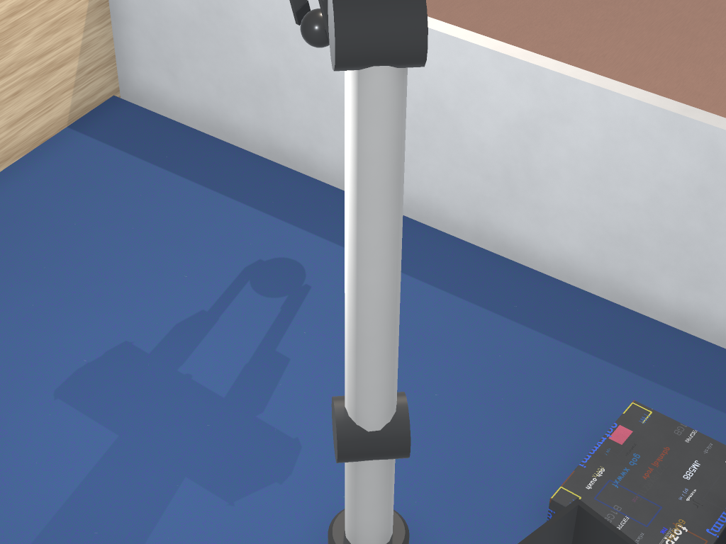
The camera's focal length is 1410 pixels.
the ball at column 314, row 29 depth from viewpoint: 1534 mm
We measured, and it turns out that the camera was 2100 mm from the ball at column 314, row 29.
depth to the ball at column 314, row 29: 2100 mm
